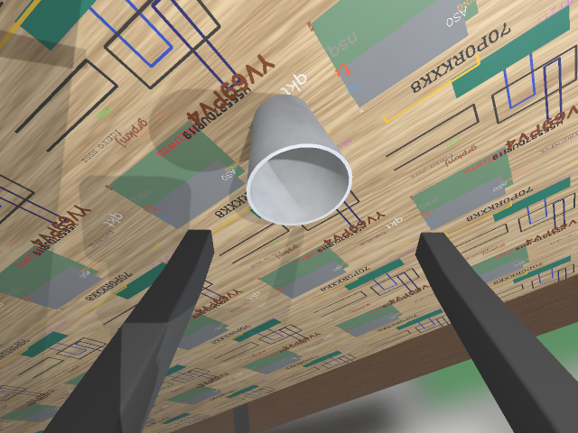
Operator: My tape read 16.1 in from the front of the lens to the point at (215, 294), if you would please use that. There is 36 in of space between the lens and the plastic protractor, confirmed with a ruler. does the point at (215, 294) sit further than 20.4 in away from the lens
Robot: No.
